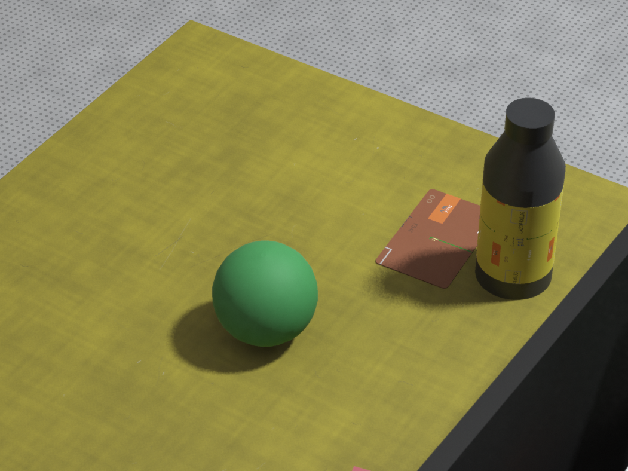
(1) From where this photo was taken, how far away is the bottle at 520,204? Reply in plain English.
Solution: The distance between the lens and the bottle at 520,204 is 40 inches.
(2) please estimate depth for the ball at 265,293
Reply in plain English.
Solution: Along the camera's viewing axis, the ball at 265,293 is 39.3 inches out.
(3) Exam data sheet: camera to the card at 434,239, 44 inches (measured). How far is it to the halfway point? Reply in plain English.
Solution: It works out to 22 inches.
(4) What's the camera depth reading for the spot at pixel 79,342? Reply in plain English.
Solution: The depth of the spot at pixel 79,342 is 41.4 inches.
